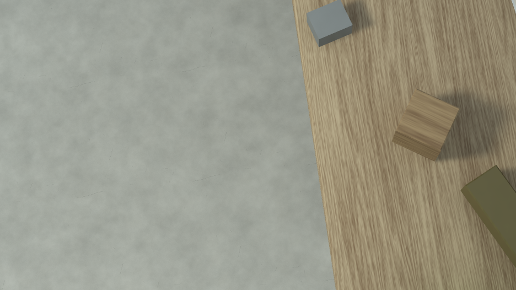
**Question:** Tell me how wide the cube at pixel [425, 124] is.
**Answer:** 42 mm

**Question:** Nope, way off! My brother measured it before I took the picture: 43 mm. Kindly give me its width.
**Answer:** 43 mm

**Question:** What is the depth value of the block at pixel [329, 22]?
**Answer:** 834 mm

